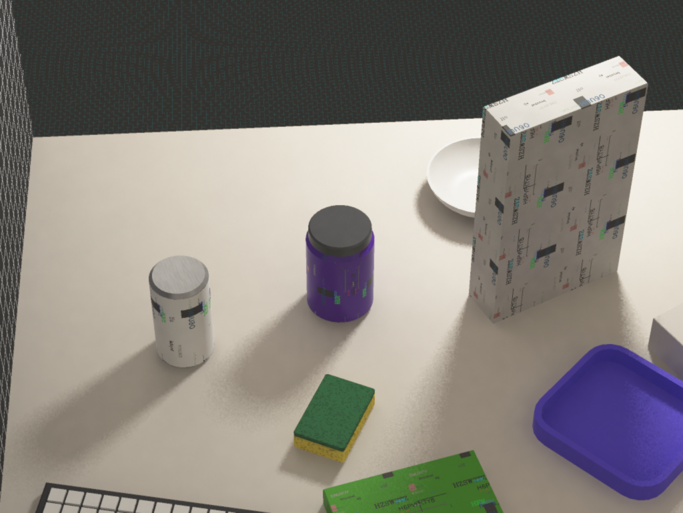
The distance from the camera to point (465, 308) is 2 m.
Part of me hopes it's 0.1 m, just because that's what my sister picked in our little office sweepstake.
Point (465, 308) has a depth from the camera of 2 m.
